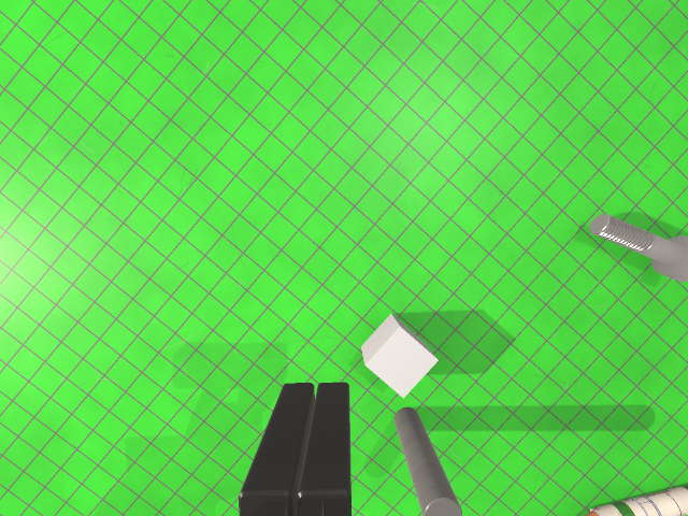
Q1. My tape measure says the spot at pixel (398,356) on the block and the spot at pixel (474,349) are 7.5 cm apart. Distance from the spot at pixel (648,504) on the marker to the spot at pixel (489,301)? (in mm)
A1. 201

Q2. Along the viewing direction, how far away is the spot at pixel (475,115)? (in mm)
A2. 233

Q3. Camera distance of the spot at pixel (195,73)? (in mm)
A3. 227

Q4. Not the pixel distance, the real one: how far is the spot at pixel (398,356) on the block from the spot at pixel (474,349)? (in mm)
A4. 75

